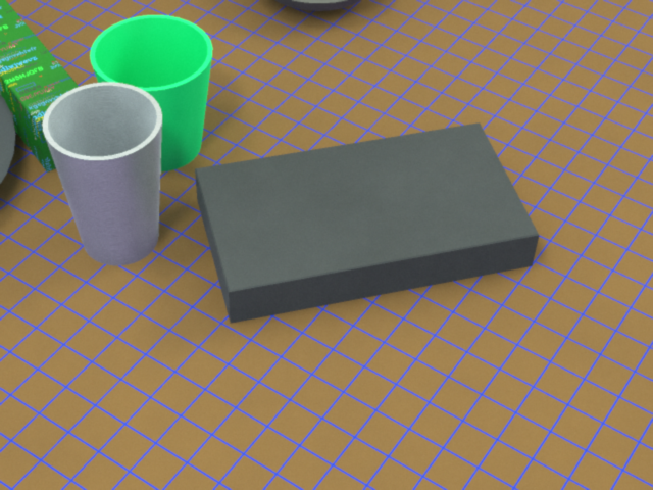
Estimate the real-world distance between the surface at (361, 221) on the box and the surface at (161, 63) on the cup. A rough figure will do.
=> 19cm
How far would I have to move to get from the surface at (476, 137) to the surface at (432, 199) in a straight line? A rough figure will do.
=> 7cm
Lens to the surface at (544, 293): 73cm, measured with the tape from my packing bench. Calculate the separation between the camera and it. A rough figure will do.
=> 73cm
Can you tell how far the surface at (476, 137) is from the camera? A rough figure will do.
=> 78cm
